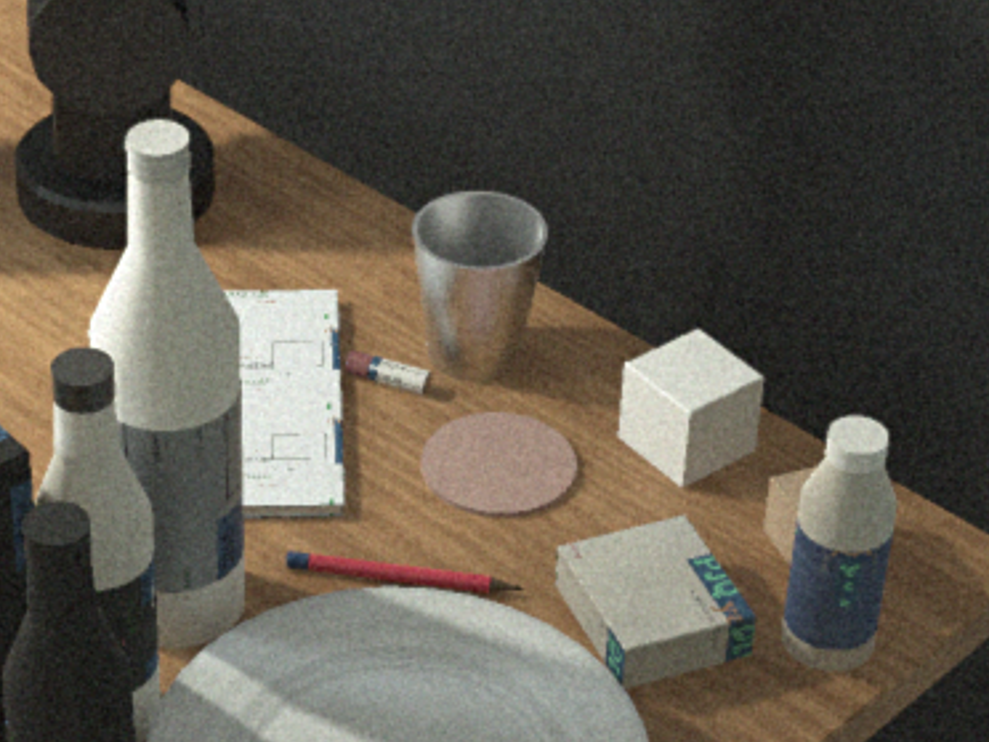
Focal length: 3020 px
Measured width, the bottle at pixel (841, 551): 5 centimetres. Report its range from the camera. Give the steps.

True size ≈ 5.0 cm, as given
Edges: (794, 537), (889, 550)
Size in the image = √((889 − 794)² + (550 − 537)²) = 96 px
Distance from the camera = focal length × true size ÷ size in the image = 3020 × 5.0 ÷ 96 = 157.3 cm
